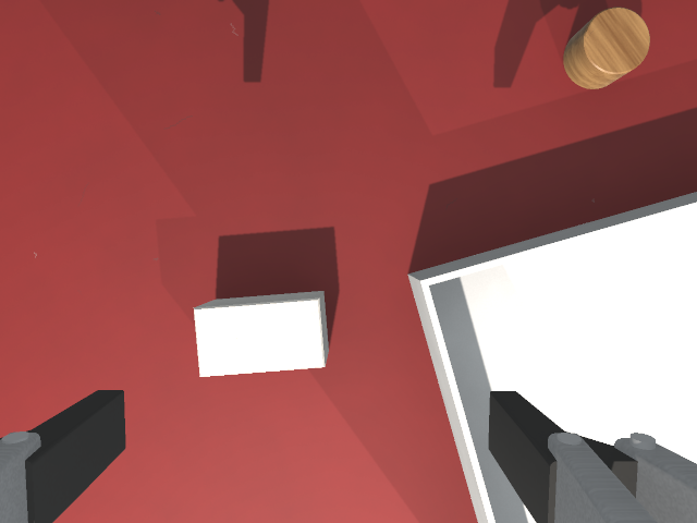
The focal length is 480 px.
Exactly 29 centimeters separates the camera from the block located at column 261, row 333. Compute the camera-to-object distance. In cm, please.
29
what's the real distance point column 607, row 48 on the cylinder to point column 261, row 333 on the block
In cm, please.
27.6
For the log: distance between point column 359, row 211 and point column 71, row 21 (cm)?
23.7
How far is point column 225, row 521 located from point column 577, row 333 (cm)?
27.9
